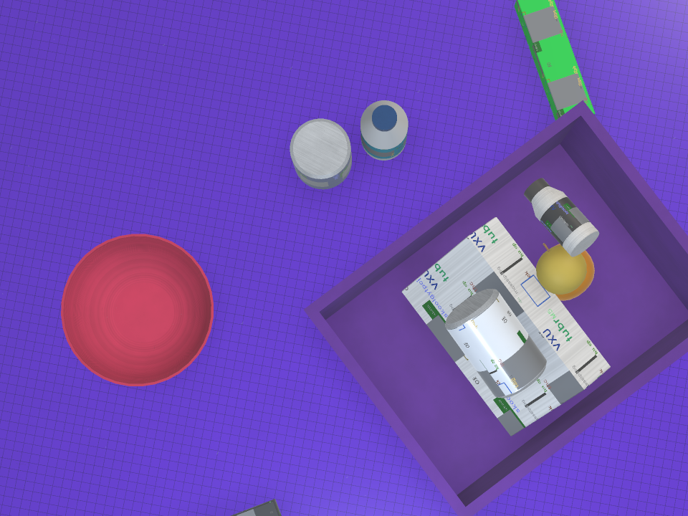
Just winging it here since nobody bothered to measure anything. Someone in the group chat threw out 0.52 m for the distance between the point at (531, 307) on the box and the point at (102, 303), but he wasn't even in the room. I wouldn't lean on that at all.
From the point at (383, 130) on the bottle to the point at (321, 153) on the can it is 0.09 m.
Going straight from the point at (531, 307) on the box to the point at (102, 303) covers 0.55 m.
